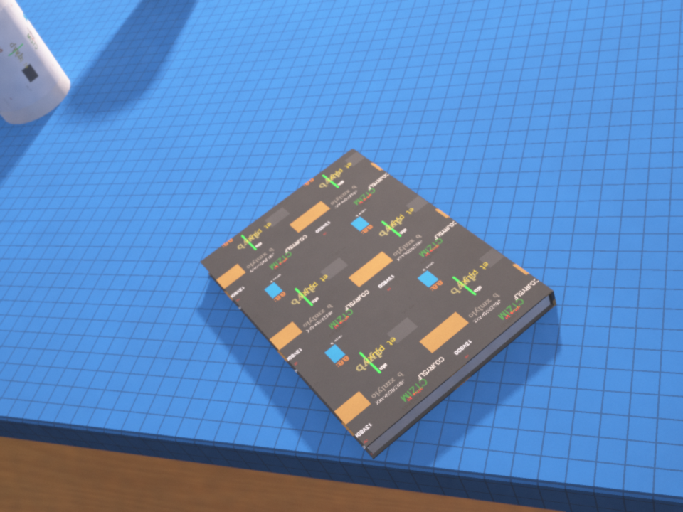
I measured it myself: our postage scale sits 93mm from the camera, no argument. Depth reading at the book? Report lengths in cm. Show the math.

Actual span ~ 12.7 cm
Opposite edges: (288, 363), (451, 218)
Apparent span = sqrt((451 - 288)**2 + (363 - 218)**2) = 218 px
Focal length ~ 840 px
Distance from the camera = focal length * actual span / apparent span = 840 * 12.7 / 218 = 48.9 cm
